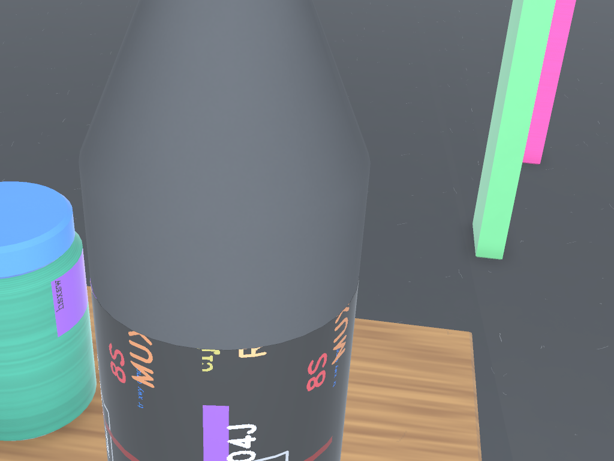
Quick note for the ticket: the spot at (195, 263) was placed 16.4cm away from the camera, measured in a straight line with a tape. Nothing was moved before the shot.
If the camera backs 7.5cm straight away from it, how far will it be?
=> 23.9cm
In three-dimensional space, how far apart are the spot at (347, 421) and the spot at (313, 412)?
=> 15.3cm
